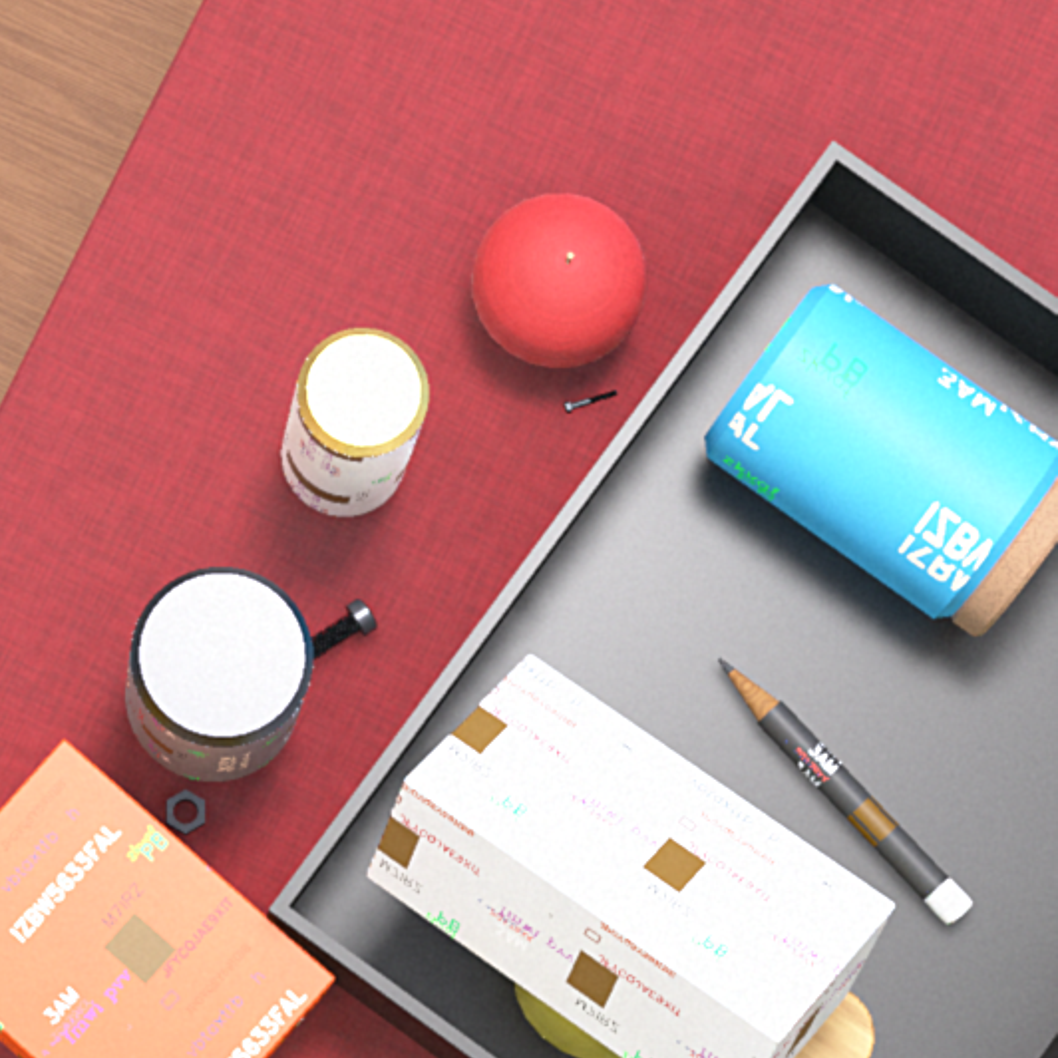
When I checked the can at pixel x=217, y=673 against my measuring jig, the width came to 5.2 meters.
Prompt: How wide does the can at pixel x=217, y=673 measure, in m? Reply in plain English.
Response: 5.2 meters can't be right. It looks like about 0.07 meters.

